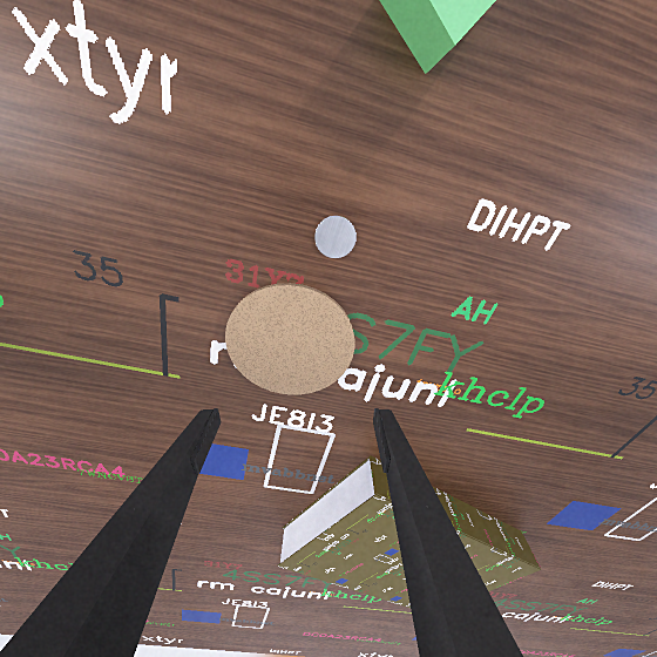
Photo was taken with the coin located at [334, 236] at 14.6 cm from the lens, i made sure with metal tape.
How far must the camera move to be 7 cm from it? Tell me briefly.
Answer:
That would be 7.6 cm.
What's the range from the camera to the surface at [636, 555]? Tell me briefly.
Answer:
Along the camera's viewing axis, the surface at [636, 555] is 31.7 cm out.
